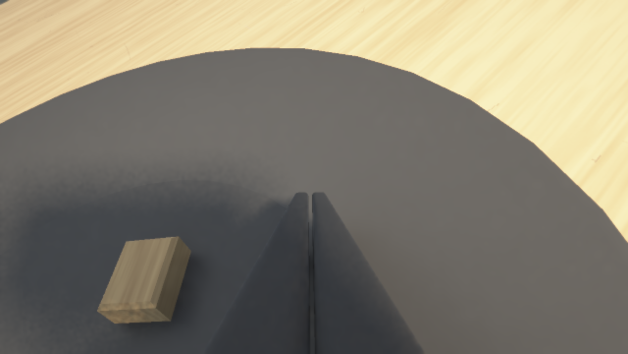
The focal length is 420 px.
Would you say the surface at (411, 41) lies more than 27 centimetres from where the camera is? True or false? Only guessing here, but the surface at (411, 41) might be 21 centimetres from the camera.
false
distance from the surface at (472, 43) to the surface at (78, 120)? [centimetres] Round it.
17 centimetres
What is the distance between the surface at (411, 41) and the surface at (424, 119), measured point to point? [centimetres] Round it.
8 centimetres
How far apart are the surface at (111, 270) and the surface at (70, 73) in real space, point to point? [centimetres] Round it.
17 centimetres
